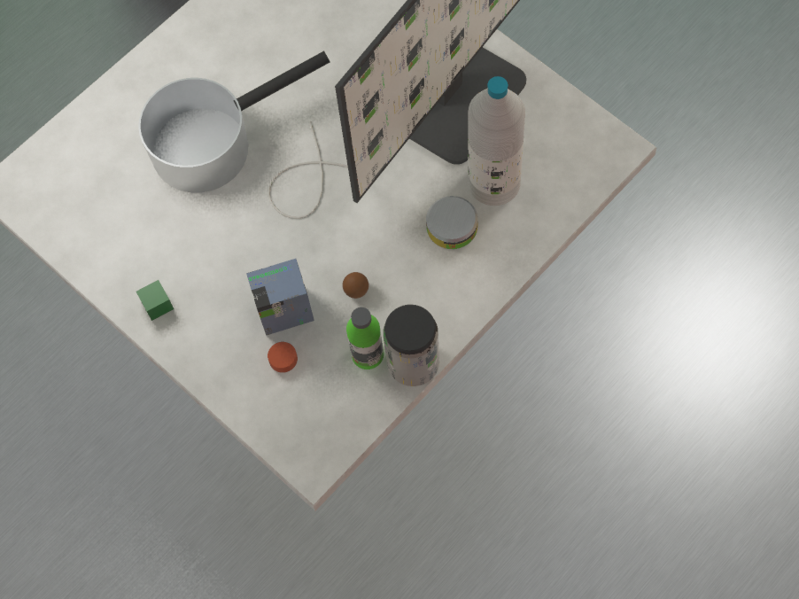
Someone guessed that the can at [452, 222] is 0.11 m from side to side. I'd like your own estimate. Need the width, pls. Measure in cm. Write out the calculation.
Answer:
Distance from the camera: about 235.8 cm
Opposite edges: (426, 222), (477, 222)
Size in the image = 477 - 426 = 51 px
Focal length: about 1440 px
Physical size = distance from the camera * size in the image / focal length = 235.8 * 51 / 1440 = 8.4 cm
